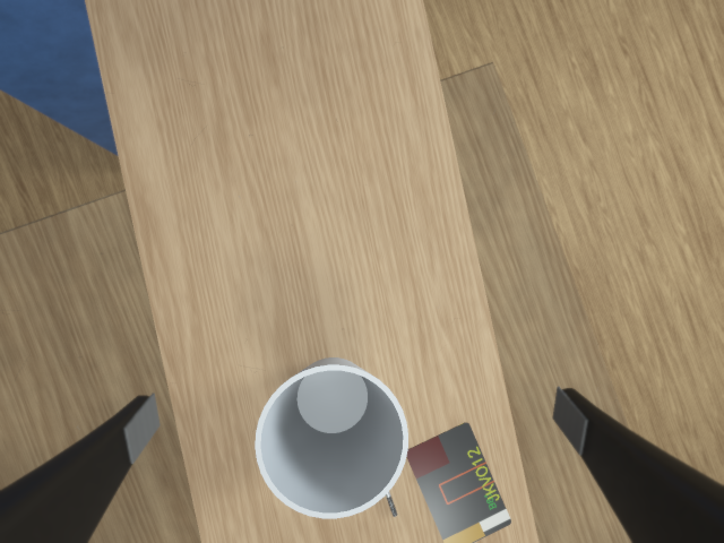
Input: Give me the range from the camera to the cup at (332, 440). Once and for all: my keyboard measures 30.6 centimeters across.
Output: Around 29.4 centimeters
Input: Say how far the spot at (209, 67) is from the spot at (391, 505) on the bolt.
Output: Around 35.1 centimeters
